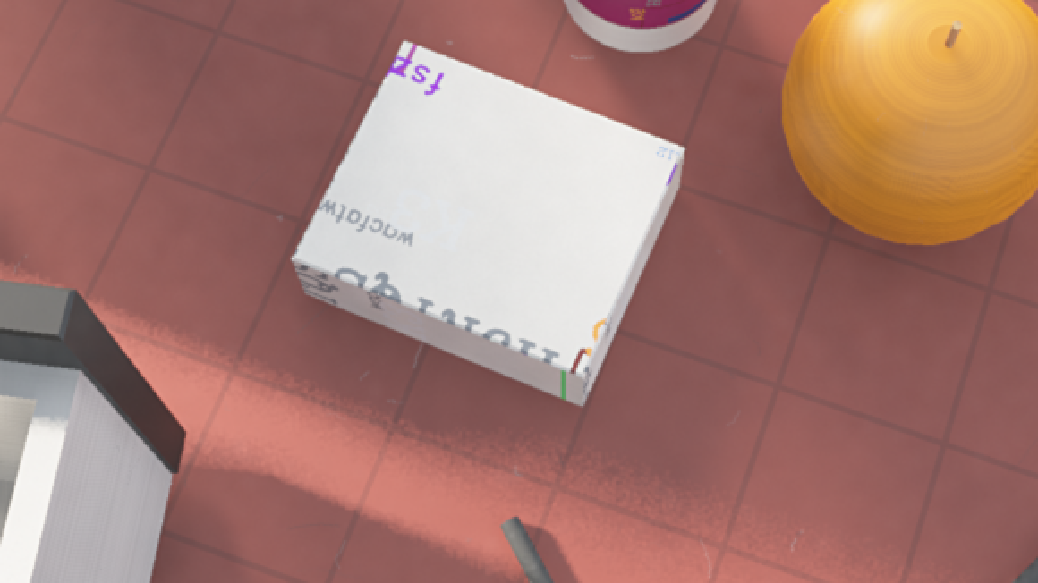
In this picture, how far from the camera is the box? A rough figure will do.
48 cm

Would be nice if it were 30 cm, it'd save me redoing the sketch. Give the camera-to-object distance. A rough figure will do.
48 cm

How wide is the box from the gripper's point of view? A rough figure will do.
9 cm

